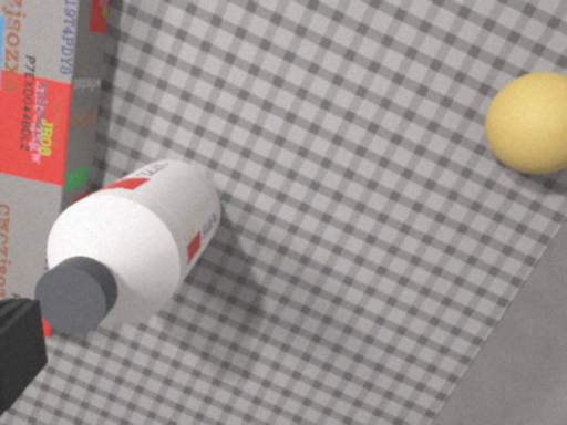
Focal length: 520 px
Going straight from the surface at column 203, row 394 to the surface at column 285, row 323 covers 8.7 cm.
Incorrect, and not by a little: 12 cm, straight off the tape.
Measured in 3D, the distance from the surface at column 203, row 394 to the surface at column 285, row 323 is 12 cm.
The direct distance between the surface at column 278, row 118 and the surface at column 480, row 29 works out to 18.3 cm.
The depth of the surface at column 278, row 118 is 46.3 cm.
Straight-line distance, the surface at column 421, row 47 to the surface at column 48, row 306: 34.5 cm.
